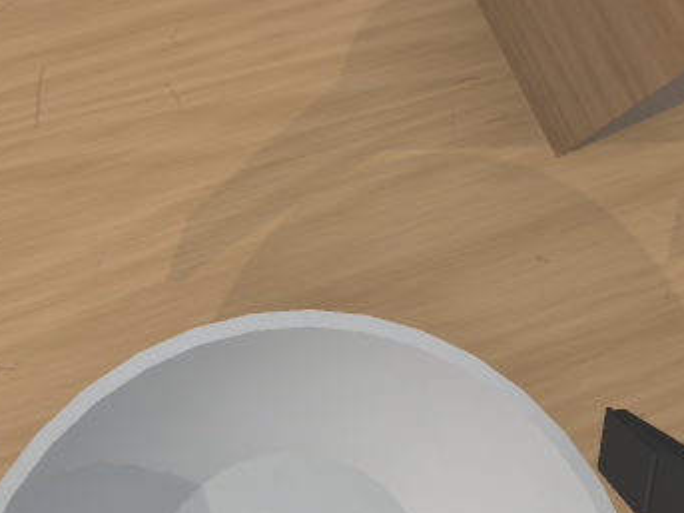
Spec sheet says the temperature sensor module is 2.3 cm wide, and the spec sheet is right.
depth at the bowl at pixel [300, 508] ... 14.2 cm
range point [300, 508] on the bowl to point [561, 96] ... 11.2 cm
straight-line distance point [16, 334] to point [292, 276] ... 6.4 cm
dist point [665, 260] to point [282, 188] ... 9.8 cm
